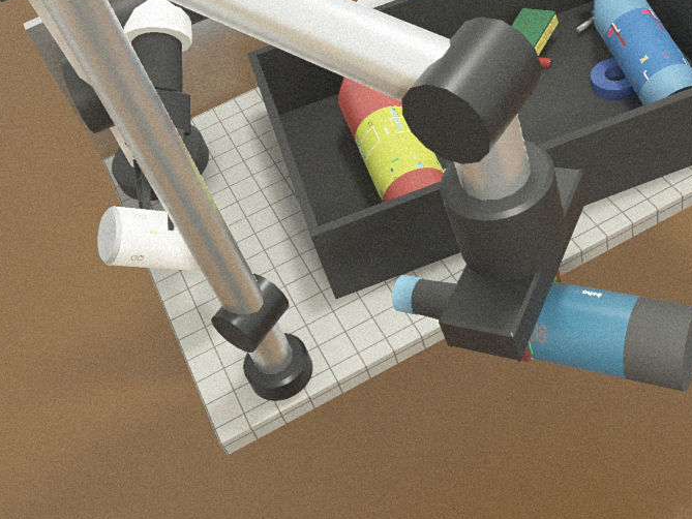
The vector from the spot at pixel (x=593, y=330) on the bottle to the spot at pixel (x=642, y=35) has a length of 70.1 cm.
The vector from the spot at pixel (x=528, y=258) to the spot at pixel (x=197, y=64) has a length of 108.7 cm.
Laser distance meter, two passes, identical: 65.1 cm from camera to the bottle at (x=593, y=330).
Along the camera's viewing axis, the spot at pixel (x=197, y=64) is 157 cm out.
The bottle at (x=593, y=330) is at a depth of 65.1 cm.
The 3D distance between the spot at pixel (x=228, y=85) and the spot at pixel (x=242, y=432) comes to 73.5 cm.
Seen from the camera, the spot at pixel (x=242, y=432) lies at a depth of 108.9 cm.
